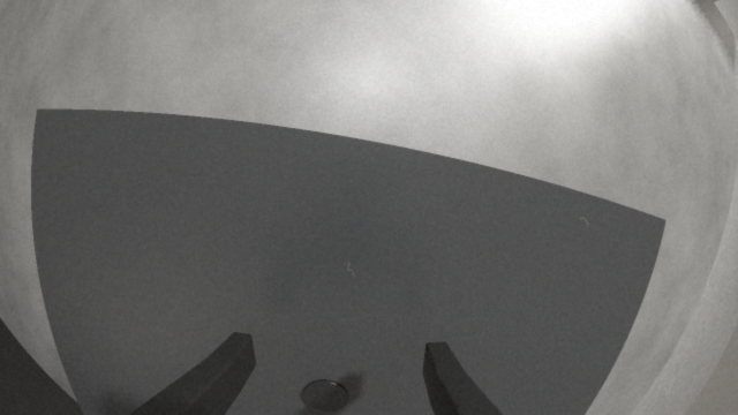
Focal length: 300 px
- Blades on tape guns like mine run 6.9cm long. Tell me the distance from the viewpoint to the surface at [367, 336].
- The surface at [367, 336] has a depth from the camera of 12cm.
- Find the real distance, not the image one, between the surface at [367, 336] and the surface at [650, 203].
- The segment joining the surface at [367, 336] and the surface at [650, 203] has a length of 17cm.
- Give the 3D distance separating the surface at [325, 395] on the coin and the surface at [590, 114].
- The segment joining the surface at [325, 395] on the coin and the surface at [590, 114] has a length of 19cm.
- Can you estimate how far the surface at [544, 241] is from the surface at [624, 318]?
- The segment joining the surface at [624, 318] and the surface at [544, 241] has a length of 9cm.
